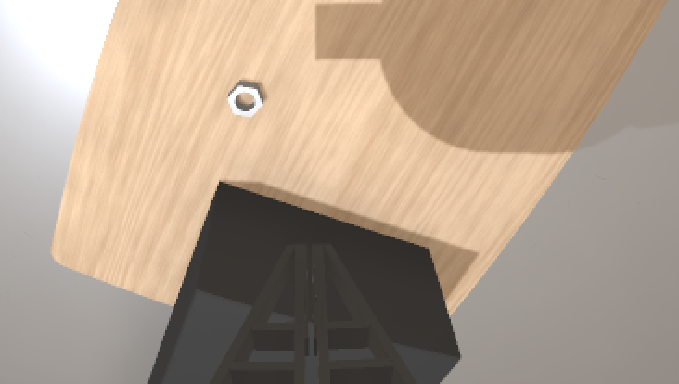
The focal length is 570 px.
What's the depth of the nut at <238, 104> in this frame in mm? 230
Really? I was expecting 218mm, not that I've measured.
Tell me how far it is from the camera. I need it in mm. 230
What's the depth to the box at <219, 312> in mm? 196
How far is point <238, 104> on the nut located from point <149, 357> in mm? 176
